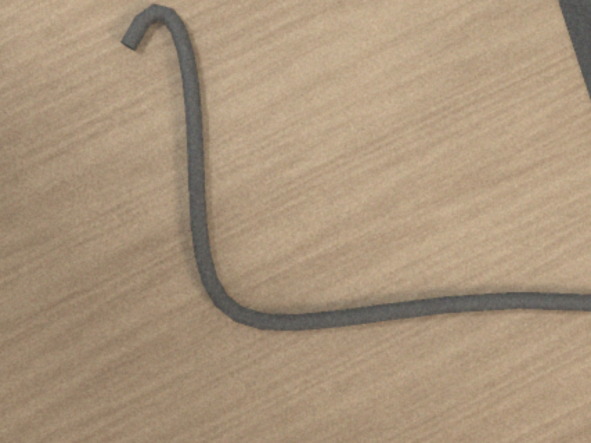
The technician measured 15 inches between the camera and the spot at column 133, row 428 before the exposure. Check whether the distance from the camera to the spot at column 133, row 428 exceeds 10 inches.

yep

